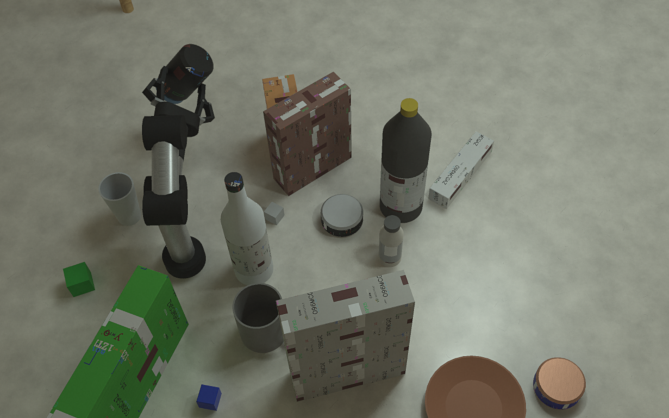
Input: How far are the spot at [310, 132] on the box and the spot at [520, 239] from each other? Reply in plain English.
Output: The 3D distance between the spot at [310, 132] on the box and the spot at [520, 239] comes to 465 mm.
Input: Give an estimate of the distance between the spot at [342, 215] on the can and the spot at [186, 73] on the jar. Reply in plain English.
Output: Straight-line distance, the spot at [342, 215] on the can to the spot at [186, 73] on the jar: 408 mm.
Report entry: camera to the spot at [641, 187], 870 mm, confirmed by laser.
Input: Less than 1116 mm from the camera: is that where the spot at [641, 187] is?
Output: Yes.
